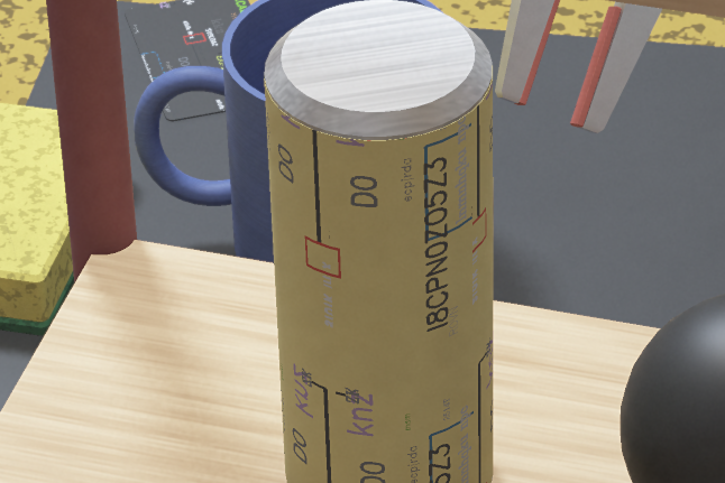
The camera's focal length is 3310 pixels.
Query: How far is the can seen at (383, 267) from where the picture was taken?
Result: 772mm.
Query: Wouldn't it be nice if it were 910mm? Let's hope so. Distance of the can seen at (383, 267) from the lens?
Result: 772mm.
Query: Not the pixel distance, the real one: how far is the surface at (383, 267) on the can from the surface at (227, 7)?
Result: 684mm.
